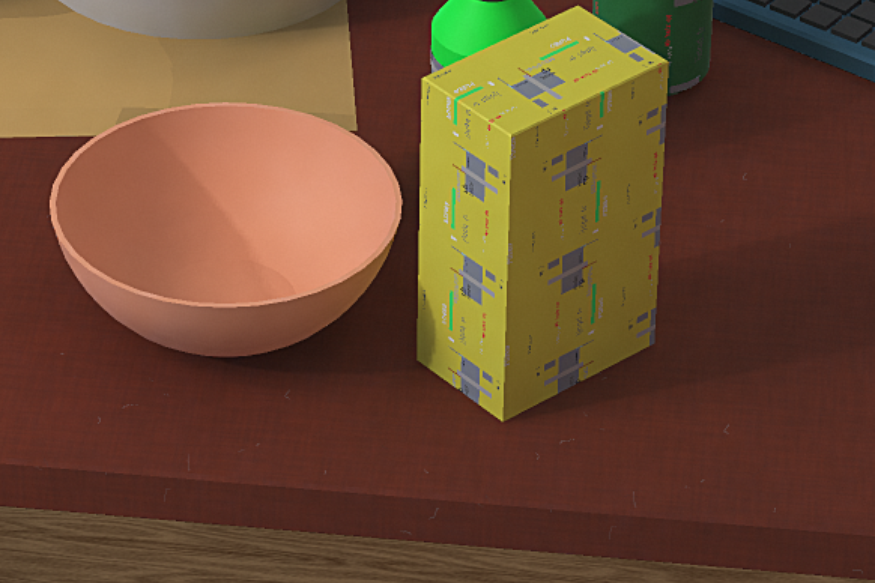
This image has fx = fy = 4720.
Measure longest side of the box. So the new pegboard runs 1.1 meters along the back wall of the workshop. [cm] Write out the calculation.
Distance from the camera ≈ 224.8 cm
Opposite edges: (539, 402), (545, 20)
Size in pixels = √((545 - 539)² + (402 - 20)²) = 382 px
Physical size = distance from the camera × size in pixels / focal length = 224.8 × 382 / 4720 = 18.2 cm
